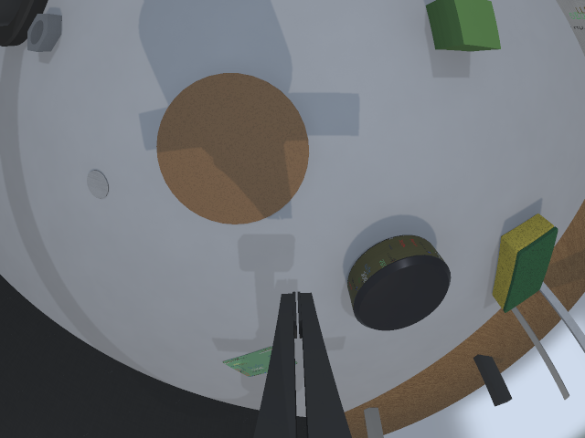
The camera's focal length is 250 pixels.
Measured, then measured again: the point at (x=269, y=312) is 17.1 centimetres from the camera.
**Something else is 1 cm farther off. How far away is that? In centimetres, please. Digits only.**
18.1

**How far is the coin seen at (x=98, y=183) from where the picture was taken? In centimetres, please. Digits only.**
11.8

